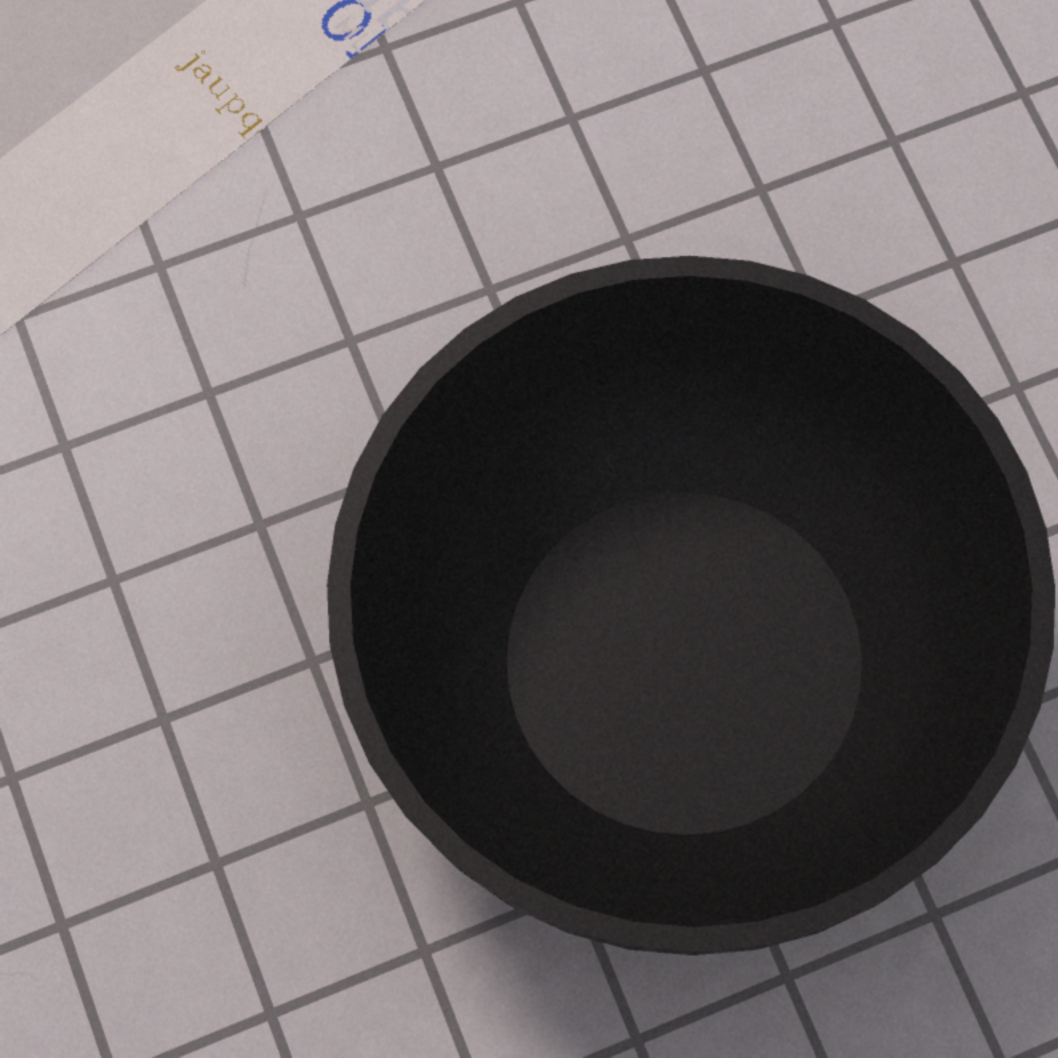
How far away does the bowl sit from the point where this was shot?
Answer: 0.392 meters
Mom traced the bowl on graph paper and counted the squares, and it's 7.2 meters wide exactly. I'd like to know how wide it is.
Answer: 7.2 meters can't be right. It looks like about 0.094 meters.
